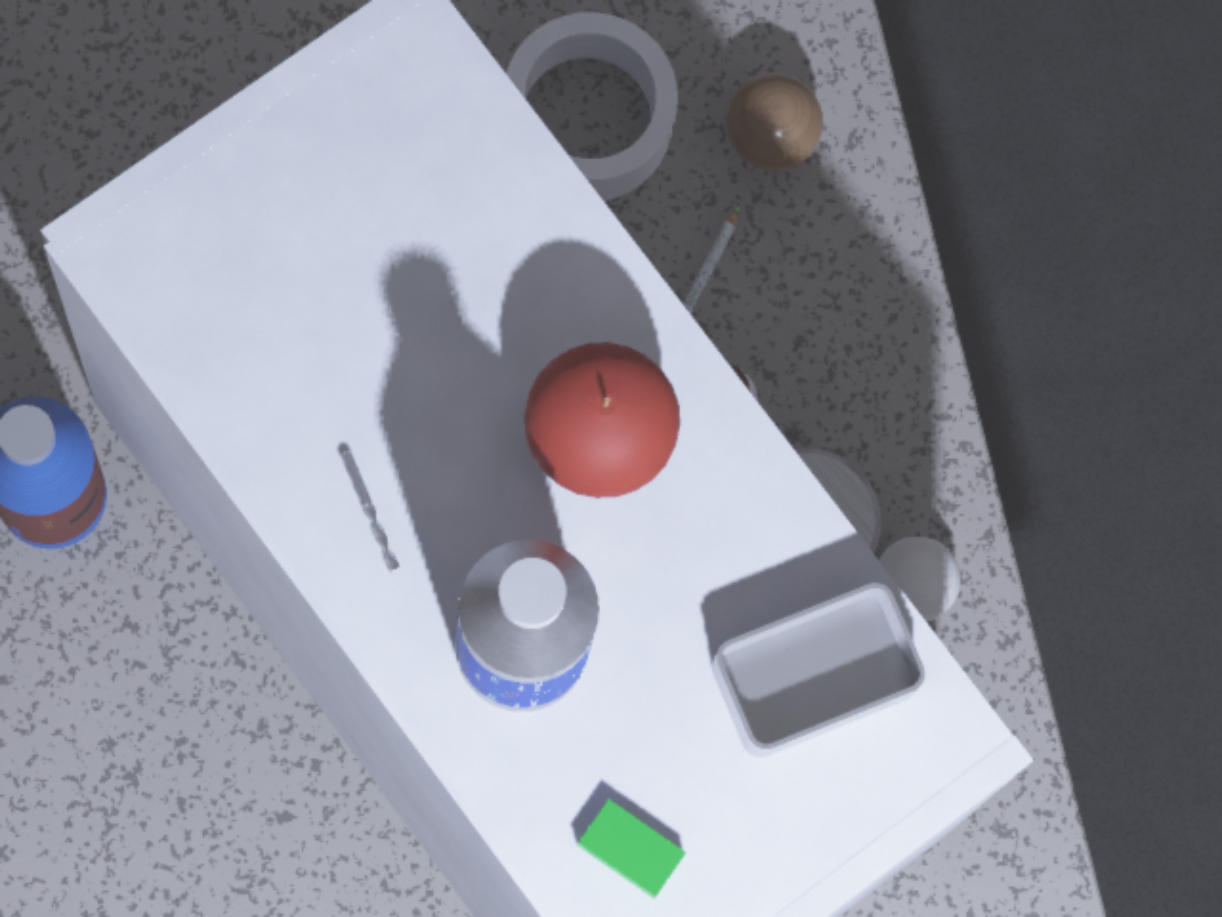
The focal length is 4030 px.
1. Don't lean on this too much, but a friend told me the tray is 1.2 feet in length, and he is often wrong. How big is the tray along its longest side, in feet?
0.3 feet
